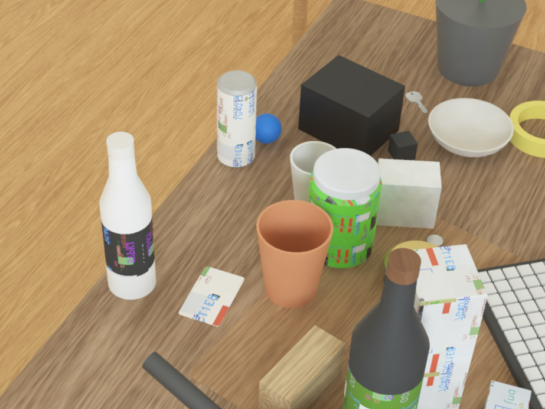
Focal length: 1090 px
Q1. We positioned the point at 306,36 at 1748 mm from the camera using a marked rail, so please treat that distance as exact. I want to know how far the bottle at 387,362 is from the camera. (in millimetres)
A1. 1030 mm from the camera.

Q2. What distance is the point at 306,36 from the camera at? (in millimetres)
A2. I'll go with the given 1748 mm.

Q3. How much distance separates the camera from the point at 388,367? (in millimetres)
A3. It's 1031 mm away.

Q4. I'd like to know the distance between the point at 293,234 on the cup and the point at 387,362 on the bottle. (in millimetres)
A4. It comes to 339 mm.

